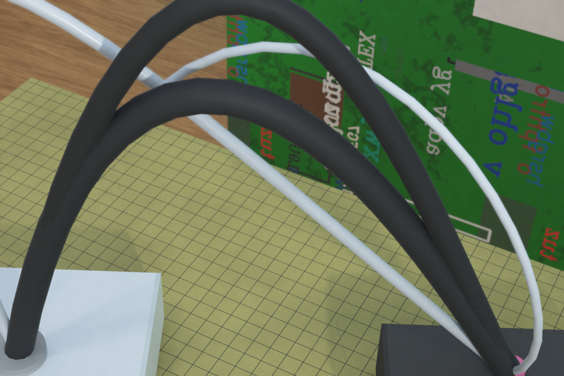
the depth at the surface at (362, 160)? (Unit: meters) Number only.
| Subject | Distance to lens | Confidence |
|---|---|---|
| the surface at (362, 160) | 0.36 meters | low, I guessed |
0.366
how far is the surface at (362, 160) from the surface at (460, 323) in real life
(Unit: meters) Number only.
0.099
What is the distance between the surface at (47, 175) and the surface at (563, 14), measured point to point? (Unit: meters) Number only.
0.403
